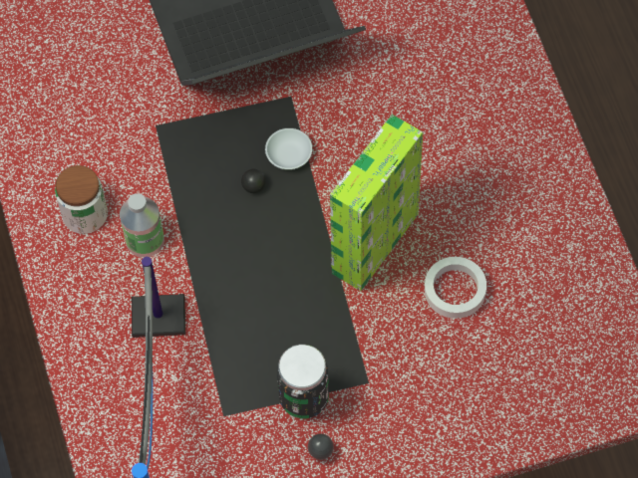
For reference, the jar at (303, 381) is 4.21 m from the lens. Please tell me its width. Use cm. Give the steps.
Depth: about 421.0 cm, as given
Endpoints: (278, 382), (327, 380)
Span in pixels = sqrt((327 - 278)^2 + (382 - 380)^2) = 49 px
Focal length: about 2030 px
True span = depth * span in pixels / focal length = 421.0 * 49 / 2030 = 10.2 cm
